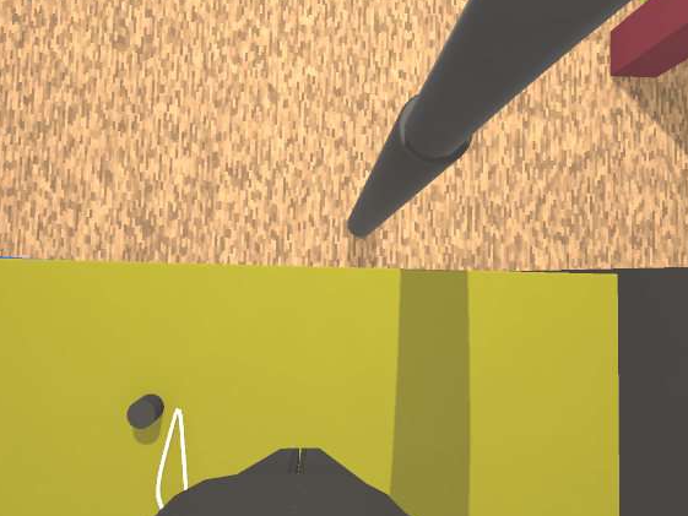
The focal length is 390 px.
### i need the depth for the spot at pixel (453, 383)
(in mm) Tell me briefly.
About 463 mm from the camera.

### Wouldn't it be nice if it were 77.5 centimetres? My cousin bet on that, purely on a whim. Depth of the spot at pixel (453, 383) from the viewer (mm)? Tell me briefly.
Approximately 463 mm.

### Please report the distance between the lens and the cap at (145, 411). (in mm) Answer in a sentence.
I'd say 416 mm.

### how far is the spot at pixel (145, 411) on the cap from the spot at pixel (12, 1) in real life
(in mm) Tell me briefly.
Around 1592 mm.

